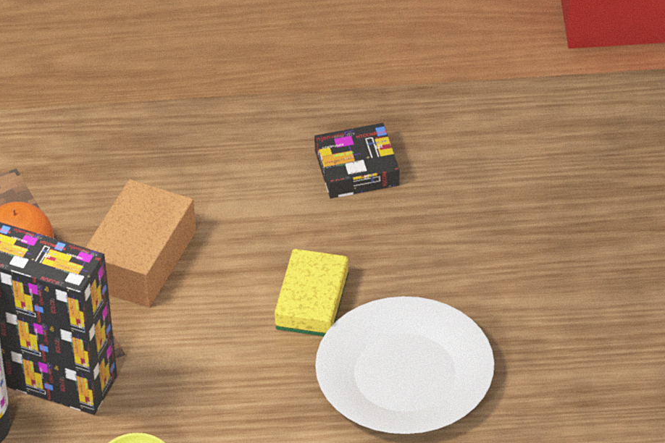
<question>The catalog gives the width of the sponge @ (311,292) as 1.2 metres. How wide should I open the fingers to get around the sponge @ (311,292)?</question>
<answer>It looks closer to 0.07 metres, so I'd double-check that 1.2 metres.</answer>
